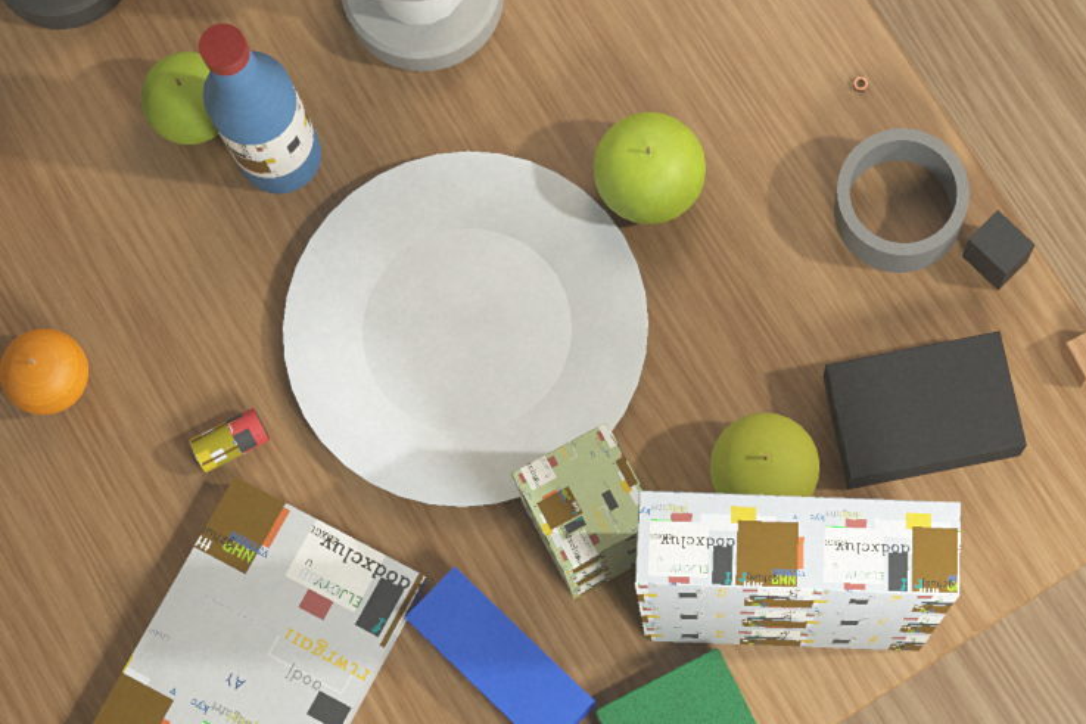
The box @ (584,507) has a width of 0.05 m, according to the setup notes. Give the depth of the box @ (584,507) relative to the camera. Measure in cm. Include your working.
Physical span = 5.0 cm (as stated)
Edge pixels: (540, 536), (638, 484)
Apparent span = √((638 − 540)² + (536 − 484)²) = 111 px
Focal length ≈ 2540 px
Depth = focal length × physical span ÷ apparent span = 2540 × 5.0 ÷ 111 = 114.4 cm
